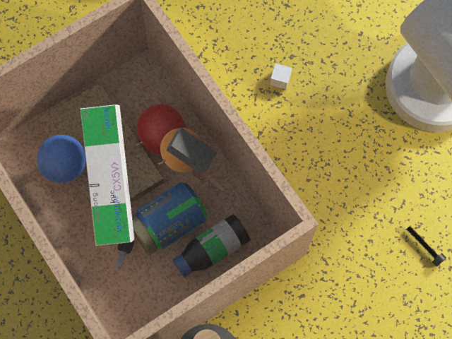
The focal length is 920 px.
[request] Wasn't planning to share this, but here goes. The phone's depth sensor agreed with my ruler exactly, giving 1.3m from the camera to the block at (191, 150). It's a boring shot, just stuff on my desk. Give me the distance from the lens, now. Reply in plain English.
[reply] Along the camera's viewing axis, the block at (191, 150) is 1.3m out.
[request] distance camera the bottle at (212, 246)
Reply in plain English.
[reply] Seen from the camera, the bottle at (212, 246) lies at a depth of 1.34m.
